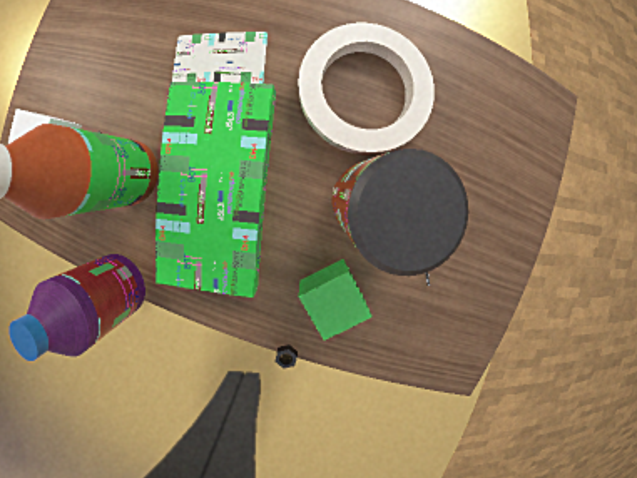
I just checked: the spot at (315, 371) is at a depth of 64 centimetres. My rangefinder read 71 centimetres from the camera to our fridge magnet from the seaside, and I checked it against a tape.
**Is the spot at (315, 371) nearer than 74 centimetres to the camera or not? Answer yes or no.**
yes

